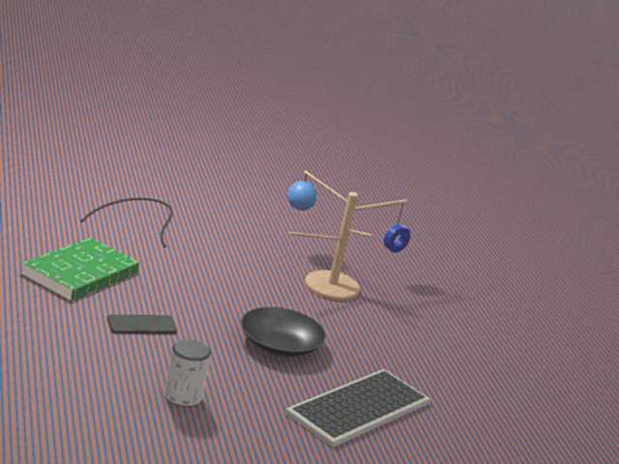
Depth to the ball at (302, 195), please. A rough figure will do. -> approx. 3 metres
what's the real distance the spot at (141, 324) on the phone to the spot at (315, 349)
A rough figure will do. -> approx. 0.4 metres
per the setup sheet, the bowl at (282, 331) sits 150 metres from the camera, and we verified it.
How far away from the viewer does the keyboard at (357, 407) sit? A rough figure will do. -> approx. 2.5 metres
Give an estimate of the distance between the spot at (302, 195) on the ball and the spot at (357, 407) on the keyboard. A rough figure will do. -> approx. 0.7 metres
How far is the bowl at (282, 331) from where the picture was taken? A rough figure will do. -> 150 metres can't be right. It looks like about 2.7 metres.
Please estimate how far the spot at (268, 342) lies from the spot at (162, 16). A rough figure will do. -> approx. 2.4 metres
